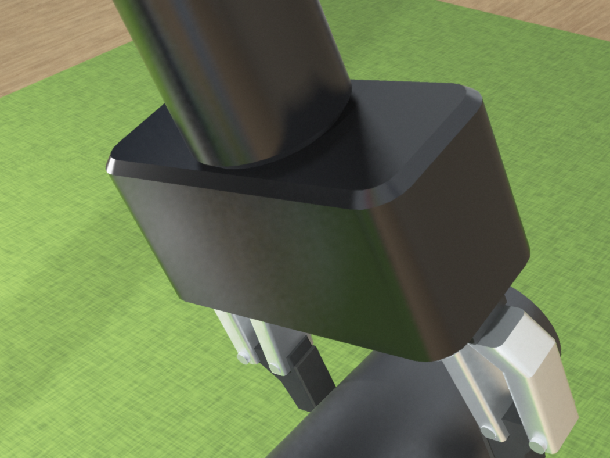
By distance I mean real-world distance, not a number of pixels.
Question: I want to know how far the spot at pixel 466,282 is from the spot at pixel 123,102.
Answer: roughly 117 cm

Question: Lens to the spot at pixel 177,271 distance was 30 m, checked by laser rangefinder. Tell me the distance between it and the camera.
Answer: It looks closer to 30 cm, so I'd double-check that 30 m.

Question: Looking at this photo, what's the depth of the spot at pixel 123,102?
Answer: roughly 136 cm

